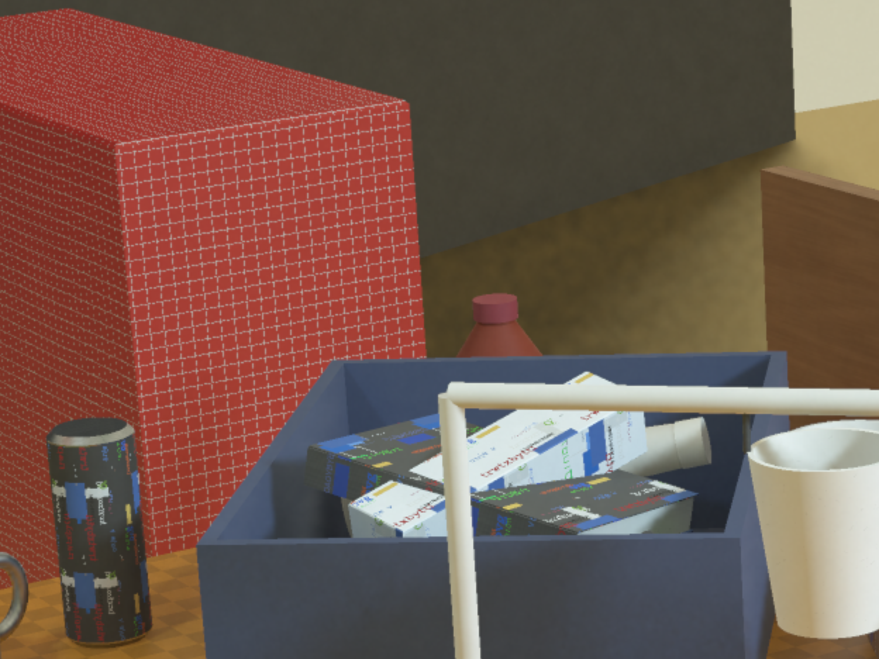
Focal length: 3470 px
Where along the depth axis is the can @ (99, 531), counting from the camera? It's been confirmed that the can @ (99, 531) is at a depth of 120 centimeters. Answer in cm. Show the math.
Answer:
Distance = 120.0 cm, as given
So the depth is 120.0 cm.
